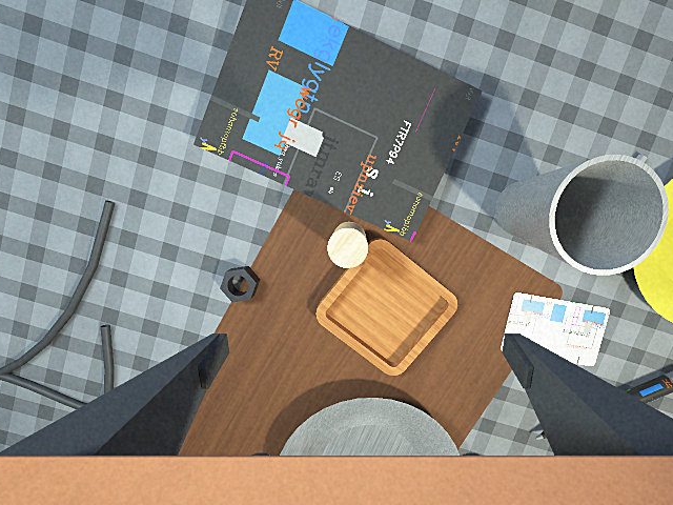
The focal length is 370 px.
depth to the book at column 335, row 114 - 280 mm.
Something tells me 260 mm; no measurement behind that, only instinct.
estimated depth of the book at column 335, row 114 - 280 mm.
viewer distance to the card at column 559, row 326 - 311 mm.
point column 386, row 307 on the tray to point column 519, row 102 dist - 197 mm.
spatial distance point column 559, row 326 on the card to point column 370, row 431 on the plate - 190 mm.
